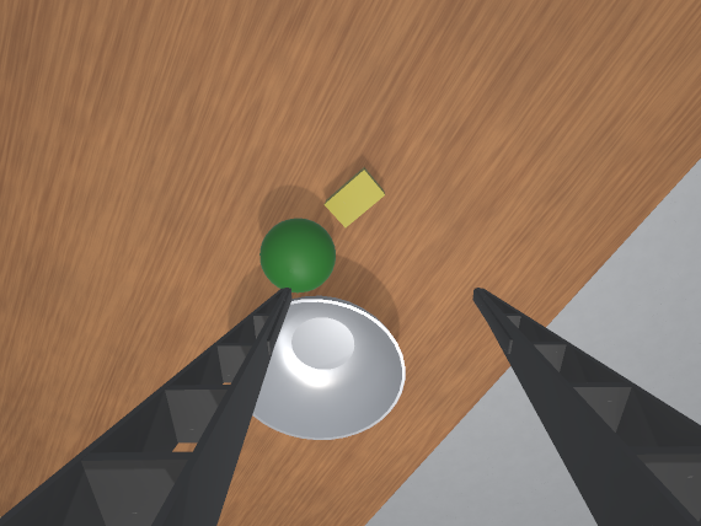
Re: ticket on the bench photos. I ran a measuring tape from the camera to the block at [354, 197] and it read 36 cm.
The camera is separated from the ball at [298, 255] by 33.1 cm.
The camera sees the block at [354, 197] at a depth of 36 cm.
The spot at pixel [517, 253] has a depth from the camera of 40.1 cm.
